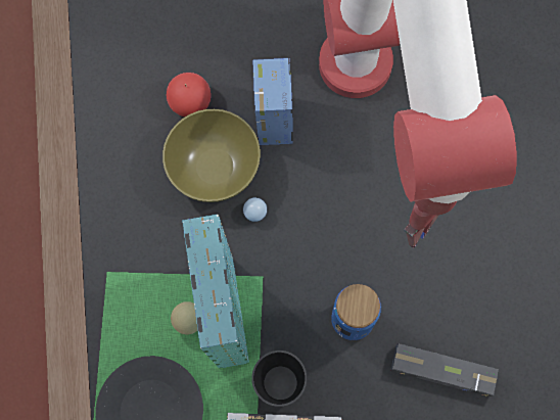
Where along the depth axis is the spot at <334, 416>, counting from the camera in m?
1.47 m
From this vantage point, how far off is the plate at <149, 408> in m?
1.473 m
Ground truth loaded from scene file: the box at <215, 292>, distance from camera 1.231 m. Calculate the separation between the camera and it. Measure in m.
1.231 m
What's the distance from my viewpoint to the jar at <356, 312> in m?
1.37 m
